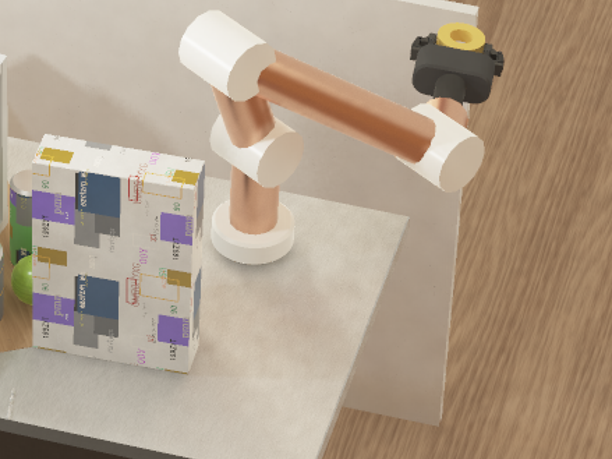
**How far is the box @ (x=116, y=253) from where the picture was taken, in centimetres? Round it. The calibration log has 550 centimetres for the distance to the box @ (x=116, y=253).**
550

